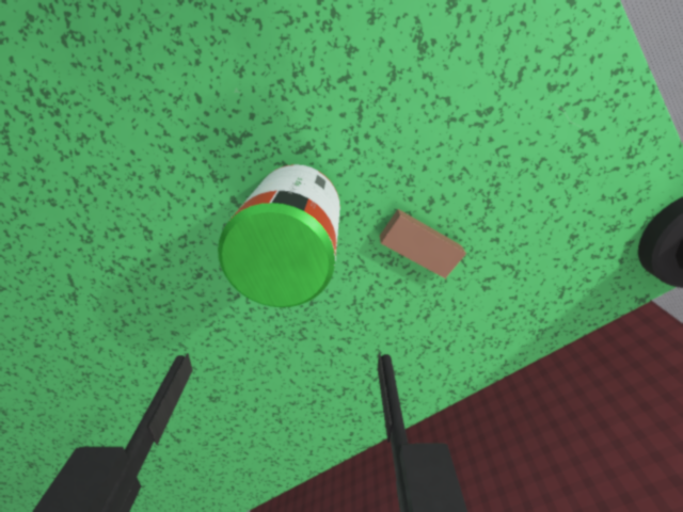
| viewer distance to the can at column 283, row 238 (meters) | 0.208 |
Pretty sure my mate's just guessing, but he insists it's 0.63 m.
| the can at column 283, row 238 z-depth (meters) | 0.208 |
